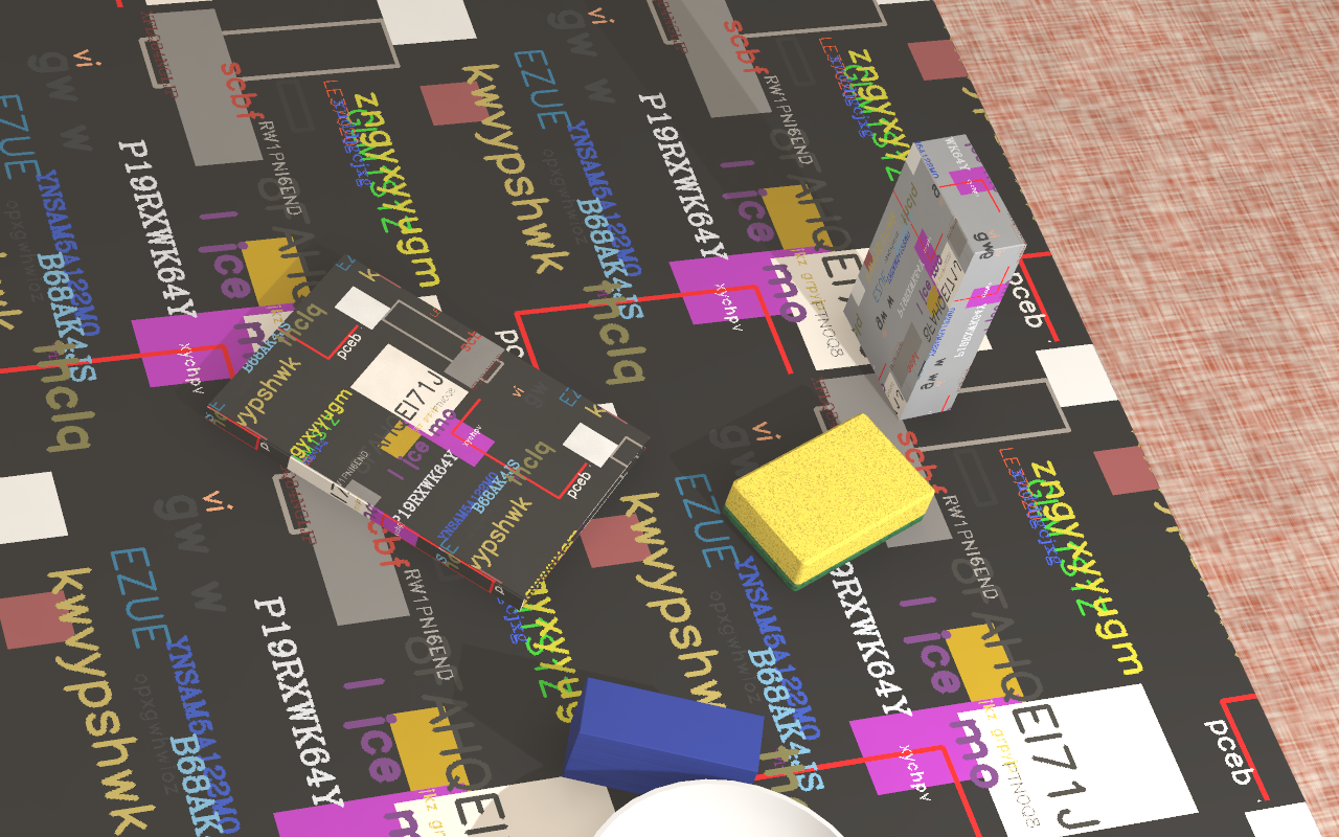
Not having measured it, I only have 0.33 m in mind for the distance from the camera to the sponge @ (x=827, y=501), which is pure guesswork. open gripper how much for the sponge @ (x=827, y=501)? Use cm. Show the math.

Depth ≈ 224.4 cm
Edges: (798, 447), (859, 554)
Size in the image = √((859 - 798)² + (554 - 447)²) = 123 px
Focal length ≈ 3680 px
True size = depth × size in the image / focal length = 224.4 × 123 / 3680 = 7.5 cm
